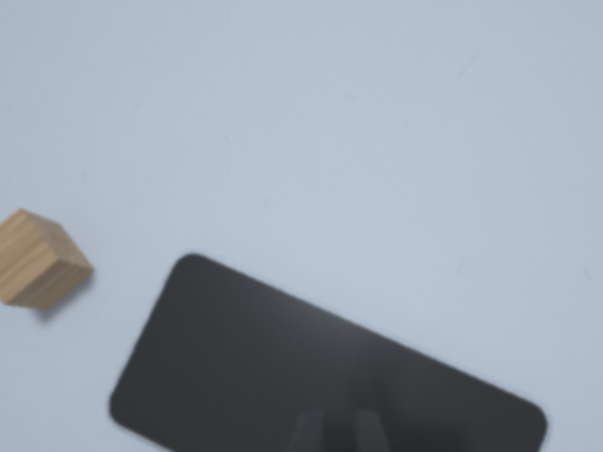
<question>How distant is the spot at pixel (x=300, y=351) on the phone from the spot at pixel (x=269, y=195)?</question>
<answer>0.062 m</answer>
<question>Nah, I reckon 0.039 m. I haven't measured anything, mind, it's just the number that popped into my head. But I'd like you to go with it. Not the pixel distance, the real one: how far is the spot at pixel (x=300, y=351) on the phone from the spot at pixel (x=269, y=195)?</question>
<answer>0.062 m</answer>
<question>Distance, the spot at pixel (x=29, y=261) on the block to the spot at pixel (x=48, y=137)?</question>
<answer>0.061 m</answer>
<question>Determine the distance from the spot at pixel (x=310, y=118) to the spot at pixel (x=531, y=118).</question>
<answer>0.084 m</answer>
